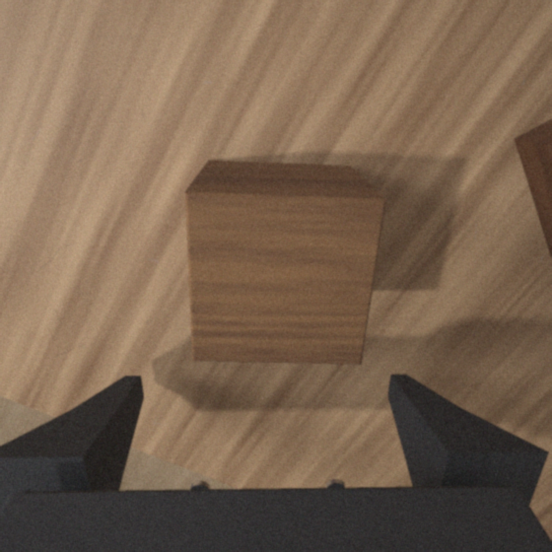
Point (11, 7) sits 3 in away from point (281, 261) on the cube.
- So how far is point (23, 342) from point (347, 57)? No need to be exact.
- Straight line: 4 in.
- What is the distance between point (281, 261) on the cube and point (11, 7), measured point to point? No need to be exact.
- I get 3 in.
